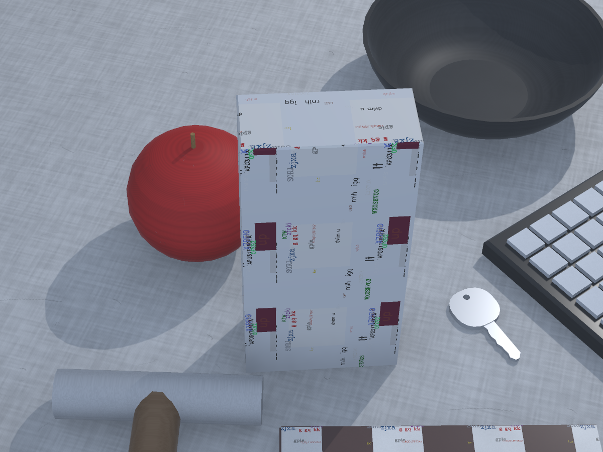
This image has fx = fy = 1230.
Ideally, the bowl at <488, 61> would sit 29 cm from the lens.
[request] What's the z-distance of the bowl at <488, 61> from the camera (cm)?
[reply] 86.7 centimeters
